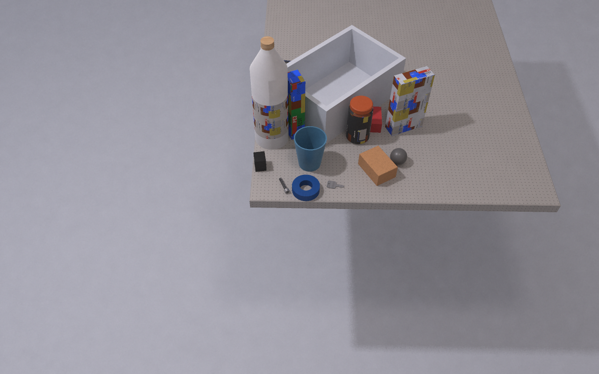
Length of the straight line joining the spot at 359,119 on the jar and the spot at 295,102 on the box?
approx. 0.16 m
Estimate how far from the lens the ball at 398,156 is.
approx. 1.42 m
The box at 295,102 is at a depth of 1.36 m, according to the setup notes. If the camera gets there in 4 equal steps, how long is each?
0.34 m
